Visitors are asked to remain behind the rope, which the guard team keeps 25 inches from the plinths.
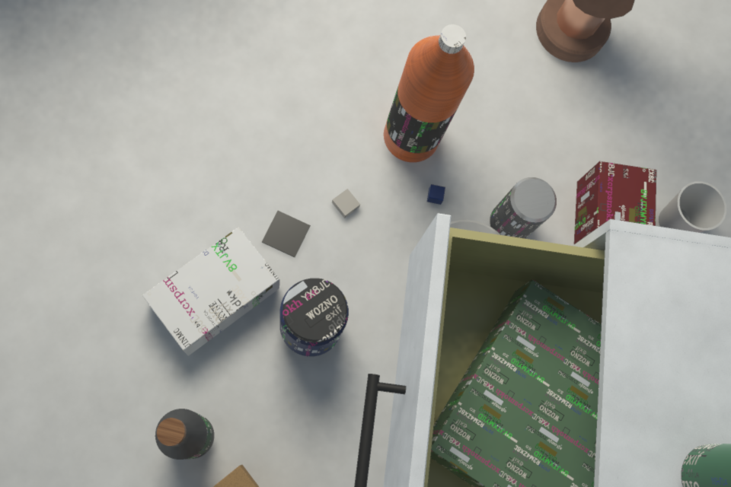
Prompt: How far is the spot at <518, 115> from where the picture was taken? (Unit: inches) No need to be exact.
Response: Estimated at 50 inches.

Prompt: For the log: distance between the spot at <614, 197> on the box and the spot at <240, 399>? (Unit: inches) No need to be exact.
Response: Estimated: 24 inches.

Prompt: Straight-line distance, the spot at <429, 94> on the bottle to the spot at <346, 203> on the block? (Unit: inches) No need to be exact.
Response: I'd say 10 inches.

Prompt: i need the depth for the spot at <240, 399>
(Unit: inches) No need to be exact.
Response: 44 inches, roughly.

